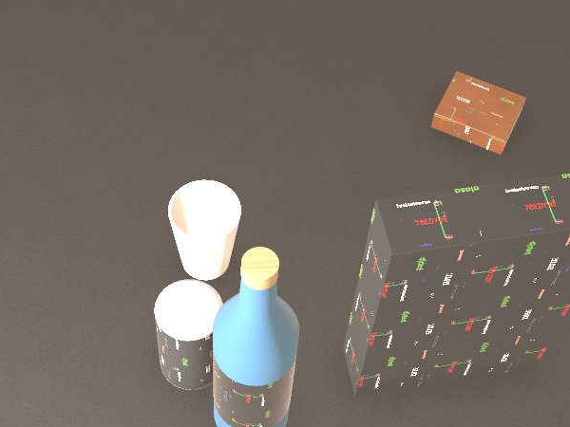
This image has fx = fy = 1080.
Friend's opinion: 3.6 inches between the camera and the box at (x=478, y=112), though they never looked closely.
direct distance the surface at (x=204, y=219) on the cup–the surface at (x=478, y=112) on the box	14.2 inches
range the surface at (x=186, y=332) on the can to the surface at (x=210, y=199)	7.5 inches
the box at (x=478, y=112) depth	51.1 inches
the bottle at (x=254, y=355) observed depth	36.3 inches
